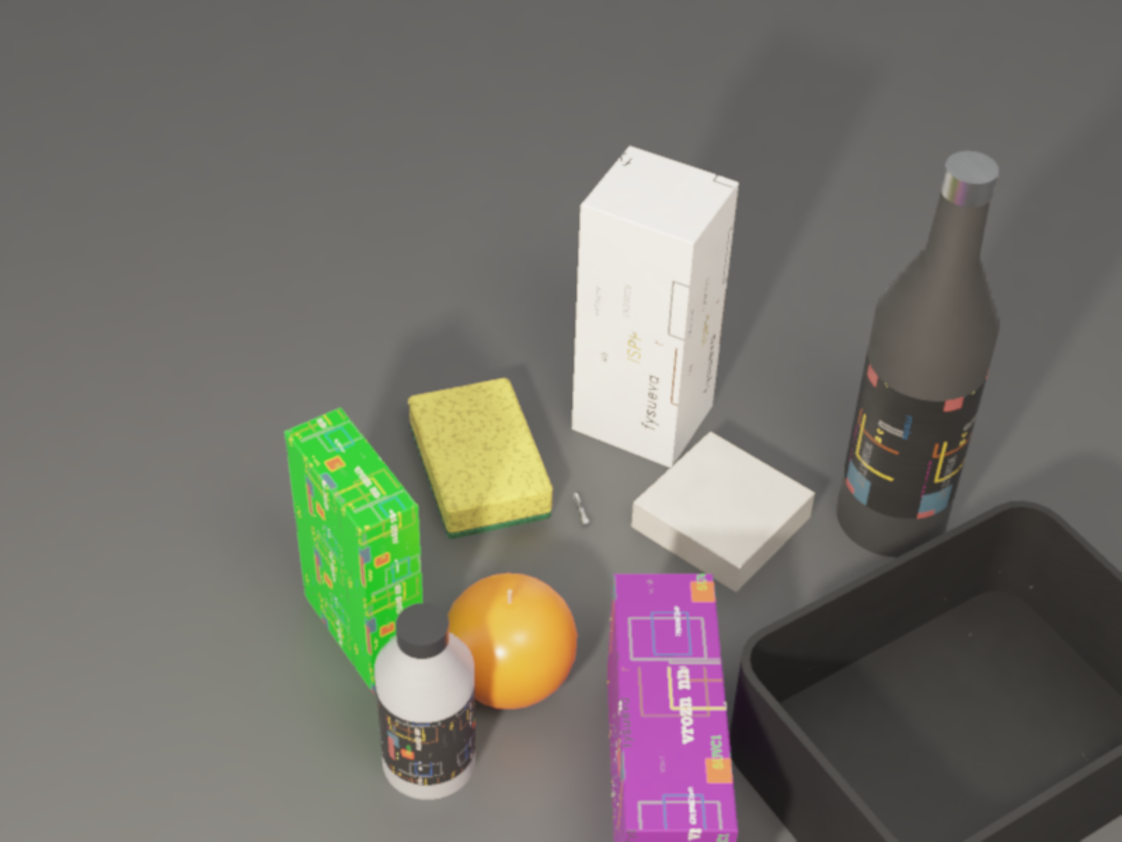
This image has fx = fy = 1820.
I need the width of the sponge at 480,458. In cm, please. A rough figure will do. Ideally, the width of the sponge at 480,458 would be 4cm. Maybe 8cm.
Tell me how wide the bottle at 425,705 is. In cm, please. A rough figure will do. Looks like 5cm.
